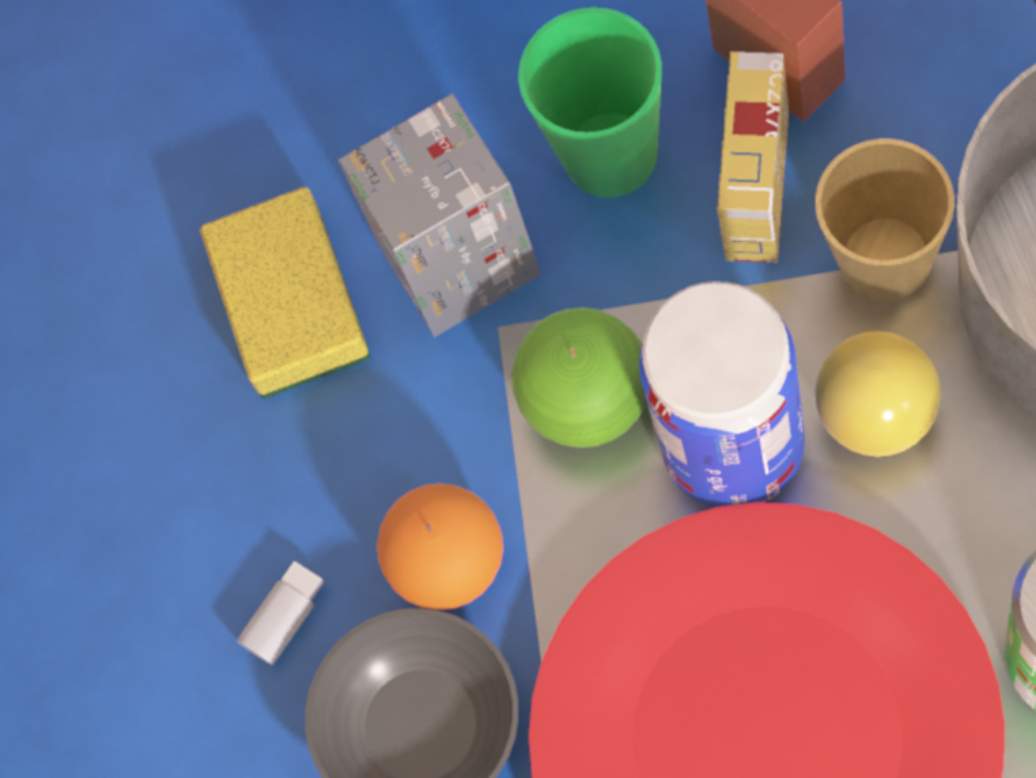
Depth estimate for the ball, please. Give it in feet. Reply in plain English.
Estimated at 4.6ft.

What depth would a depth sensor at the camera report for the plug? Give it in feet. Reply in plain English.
I'd say 4.7ft.

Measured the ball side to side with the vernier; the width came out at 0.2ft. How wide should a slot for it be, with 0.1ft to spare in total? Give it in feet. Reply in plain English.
That comes to 0.3ft.

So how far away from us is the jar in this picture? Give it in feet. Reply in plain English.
That's 4ft.

